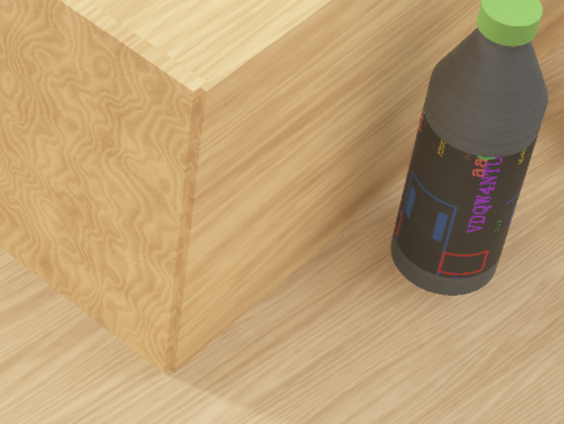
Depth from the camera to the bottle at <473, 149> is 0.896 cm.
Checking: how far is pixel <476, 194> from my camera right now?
0.919 meters
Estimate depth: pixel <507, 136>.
0.889 meters
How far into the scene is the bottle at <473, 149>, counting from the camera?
0.896 cm can't be right. It looks like about 0.896 meters.
